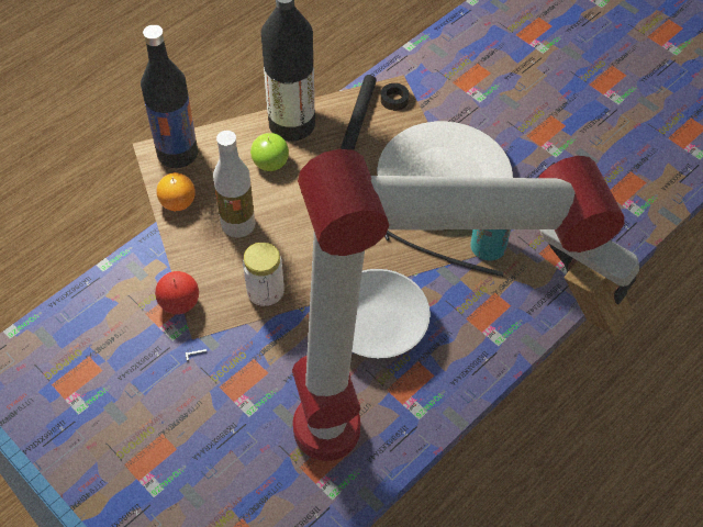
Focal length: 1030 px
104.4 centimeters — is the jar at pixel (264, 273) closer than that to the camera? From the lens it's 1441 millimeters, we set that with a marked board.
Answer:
nope
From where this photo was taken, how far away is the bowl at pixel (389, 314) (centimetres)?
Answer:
150.6 centimeters
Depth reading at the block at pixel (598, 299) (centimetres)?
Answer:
126.2 centimeters
